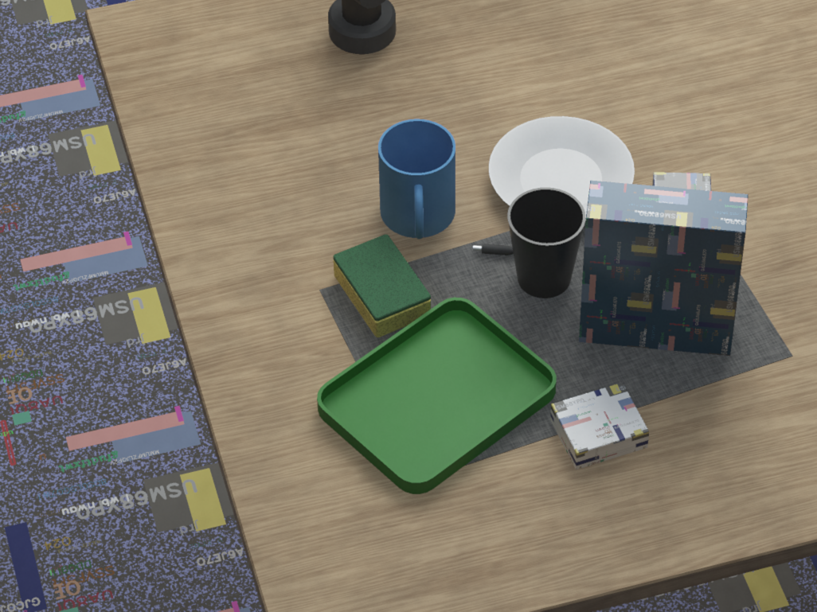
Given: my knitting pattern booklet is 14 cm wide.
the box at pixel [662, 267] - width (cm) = 17
